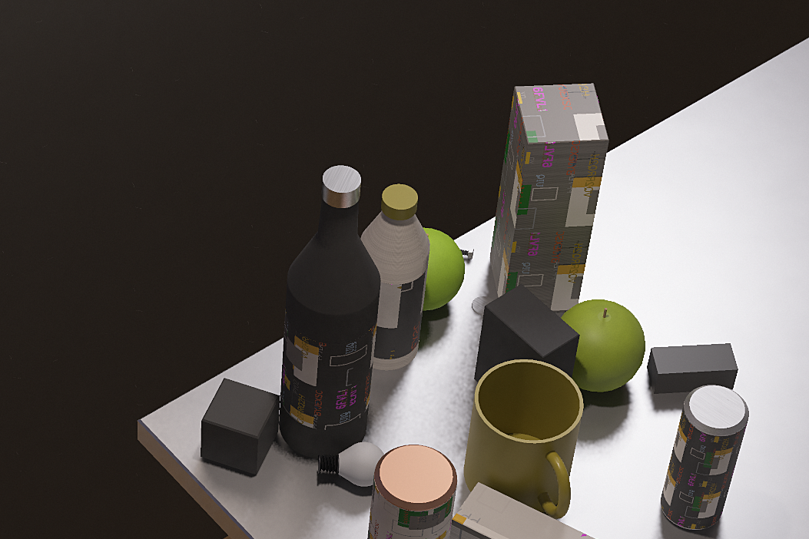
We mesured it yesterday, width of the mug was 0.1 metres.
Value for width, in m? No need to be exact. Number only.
0.1
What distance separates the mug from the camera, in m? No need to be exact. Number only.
2.4
